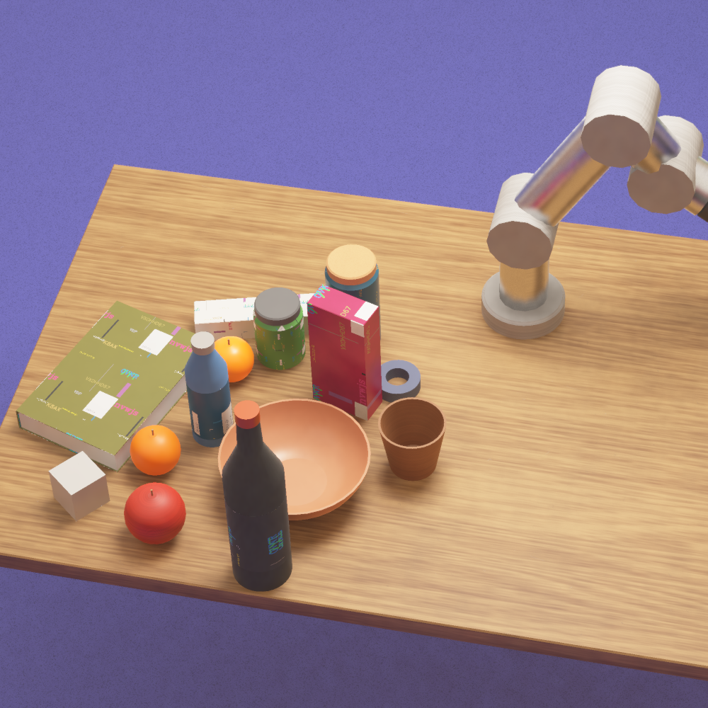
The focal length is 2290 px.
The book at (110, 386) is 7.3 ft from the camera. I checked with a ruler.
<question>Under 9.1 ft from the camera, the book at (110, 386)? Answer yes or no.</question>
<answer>Yes.</answer>
